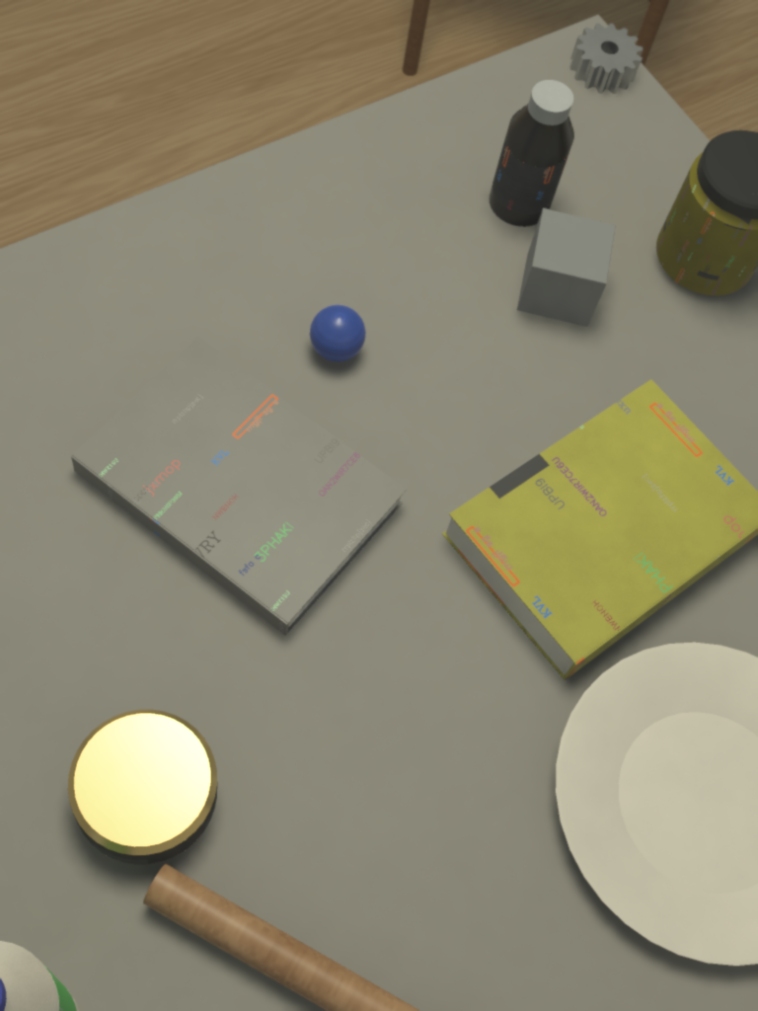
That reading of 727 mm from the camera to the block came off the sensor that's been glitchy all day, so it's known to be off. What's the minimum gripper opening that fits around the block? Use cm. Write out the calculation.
Depth: about 91.4 cm
Endpoints: (527, 258), (607, 277)
Size in pixels = sqrt((607 - 527)^2 + (277 - 258)^2) = 82 px
Focal length: about 1280 px
Real size = depth * size in pixels / focal length = 91.4 * 82 / 1280 = 5.9 cm
